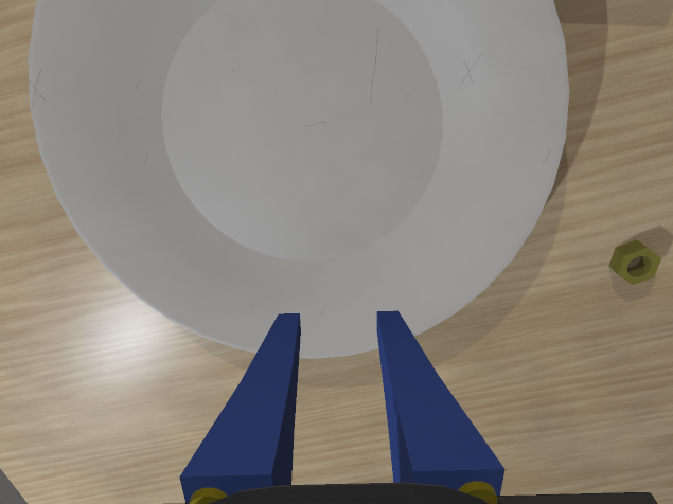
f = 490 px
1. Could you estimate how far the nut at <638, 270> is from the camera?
10.3 in
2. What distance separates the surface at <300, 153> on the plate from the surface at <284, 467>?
7 in
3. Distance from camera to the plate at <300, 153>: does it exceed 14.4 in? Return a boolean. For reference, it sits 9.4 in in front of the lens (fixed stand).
false
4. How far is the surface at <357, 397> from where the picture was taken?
12.2 in
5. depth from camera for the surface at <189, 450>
13.1 in
